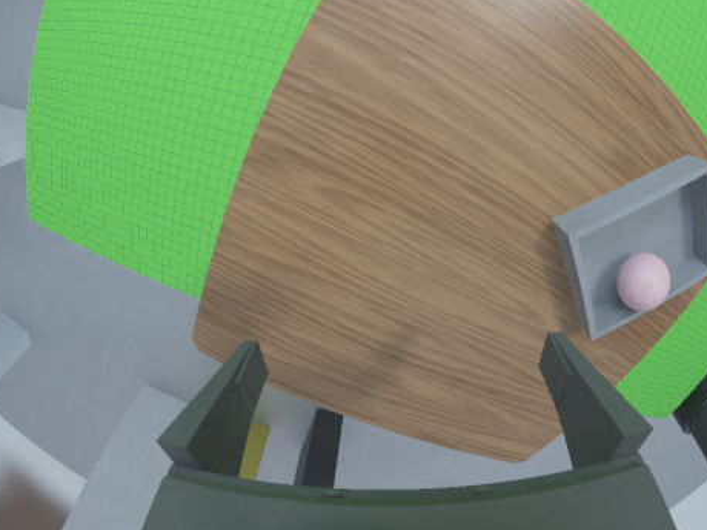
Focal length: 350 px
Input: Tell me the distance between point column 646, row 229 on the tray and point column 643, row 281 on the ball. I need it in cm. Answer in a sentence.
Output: A straight line from point column 646, row 229 on the tray to point column 643, row 281 on the ball would be 4.8 cm long.
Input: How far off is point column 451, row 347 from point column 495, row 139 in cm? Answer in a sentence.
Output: The direct distance between point column 495, row 139 and point column 451, row 347 works out to 16 cm.
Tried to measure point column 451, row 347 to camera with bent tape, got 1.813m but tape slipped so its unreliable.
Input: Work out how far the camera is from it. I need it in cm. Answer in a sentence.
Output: The distance between the lens and point column 451, row 347 is 26.2 cm.
